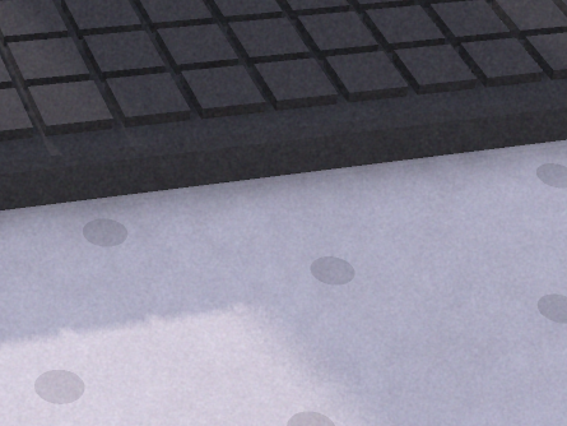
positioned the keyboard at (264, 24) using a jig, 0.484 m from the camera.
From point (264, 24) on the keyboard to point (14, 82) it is 0.068 m.
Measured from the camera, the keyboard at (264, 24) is 0.484 m away.
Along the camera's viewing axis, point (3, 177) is 0.43 m out.
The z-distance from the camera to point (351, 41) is 0.483 m.
